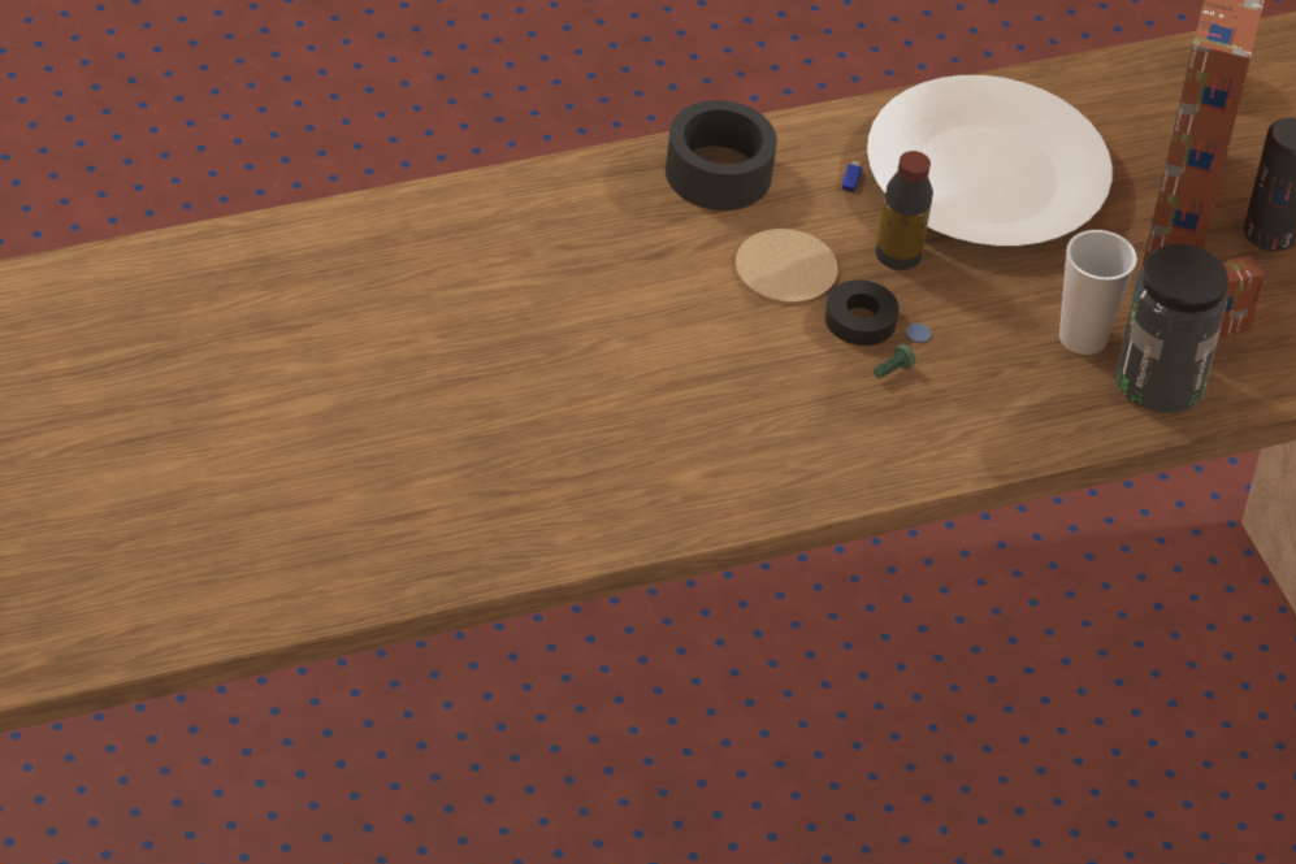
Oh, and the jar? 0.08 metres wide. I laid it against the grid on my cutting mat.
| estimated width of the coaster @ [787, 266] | 0.09 metres |
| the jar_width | 0.08 metres |
